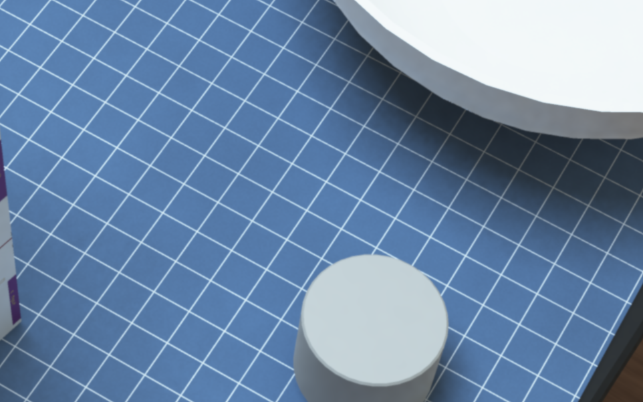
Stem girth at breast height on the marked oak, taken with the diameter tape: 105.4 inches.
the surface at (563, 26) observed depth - 23.7 inches
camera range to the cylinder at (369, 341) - 20 inches
